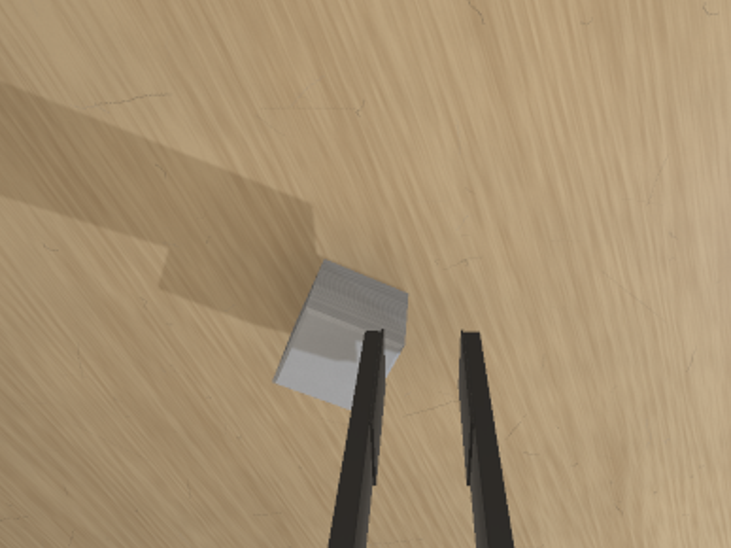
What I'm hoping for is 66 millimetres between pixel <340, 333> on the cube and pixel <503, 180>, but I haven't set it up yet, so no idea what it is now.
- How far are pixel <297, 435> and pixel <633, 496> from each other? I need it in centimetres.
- approx 15.3 cm
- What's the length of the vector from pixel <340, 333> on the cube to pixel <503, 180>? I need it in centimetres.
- About 7.1 cm apart.
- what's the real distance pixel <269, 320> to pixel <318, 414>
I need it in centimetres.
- 4.9 cm or so.
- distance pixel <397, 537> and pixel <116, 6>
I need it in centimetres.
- Close to 24.4 cm.
